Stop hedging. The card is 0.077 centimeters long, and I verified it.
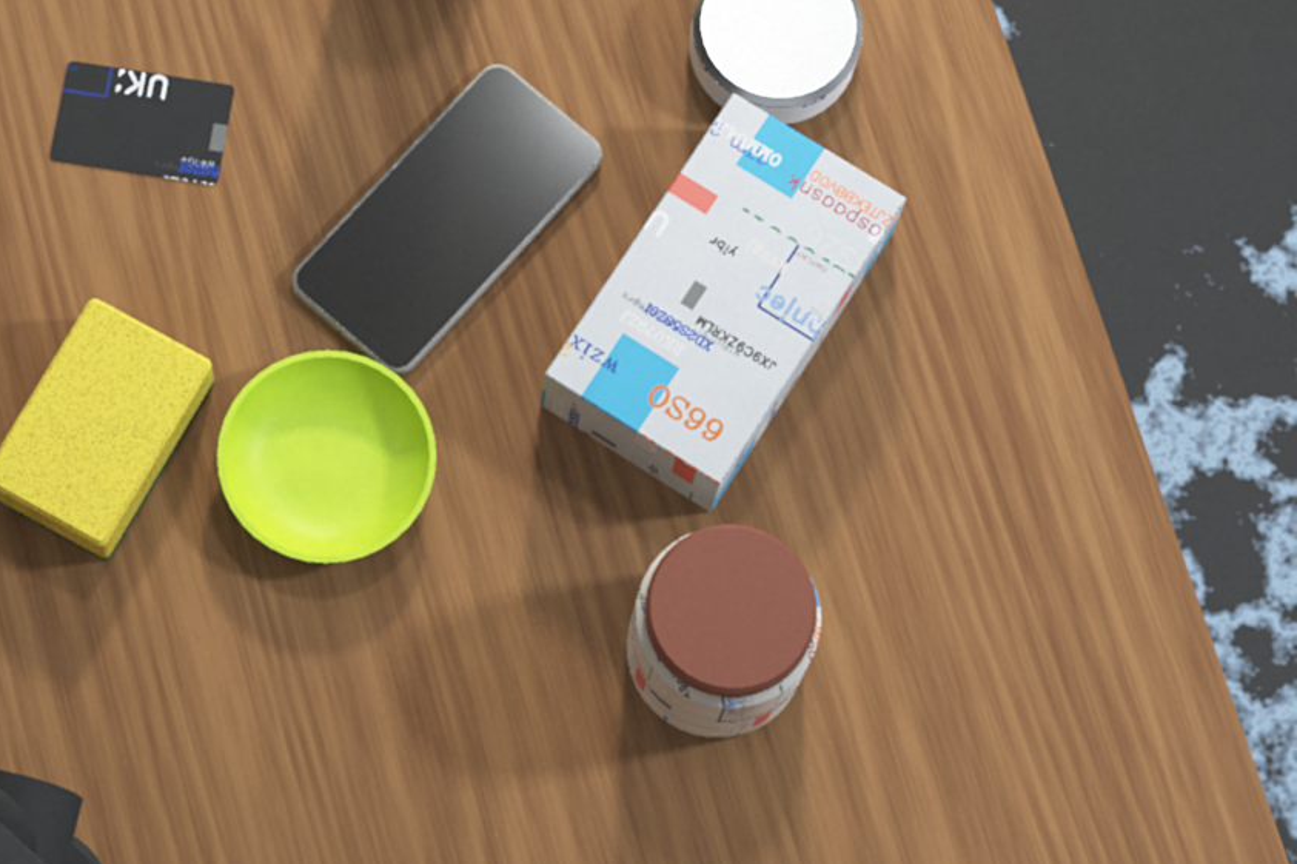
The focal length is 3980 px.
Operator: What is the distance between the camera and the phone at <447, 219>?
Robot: approximately 199 centimeters
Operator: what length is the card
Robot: 0.077 centimeters can't be right. It looks like about 9 centimeters.
